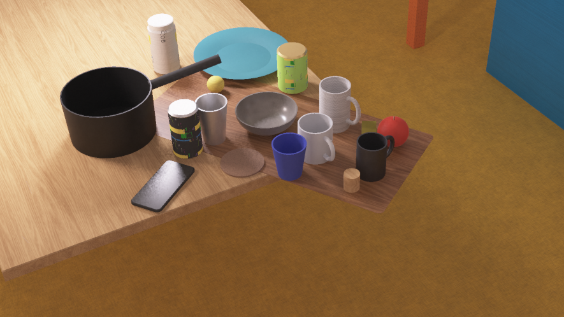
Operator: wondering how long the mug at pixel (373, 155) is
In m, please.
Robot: approx. 0.11 meters
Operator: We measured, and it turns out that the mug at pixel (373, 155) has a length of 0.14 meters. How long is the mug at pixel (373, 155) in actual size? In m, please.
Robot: 0.14 meters
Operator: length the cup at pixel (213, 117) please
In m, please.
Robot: approx. 0.15 meters
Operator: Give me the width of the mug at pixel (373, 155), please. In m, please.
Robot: approx. 0.08 meters
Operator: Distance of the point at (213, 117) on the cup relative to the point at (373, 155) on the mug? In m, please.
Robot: approx. 0.49 meters
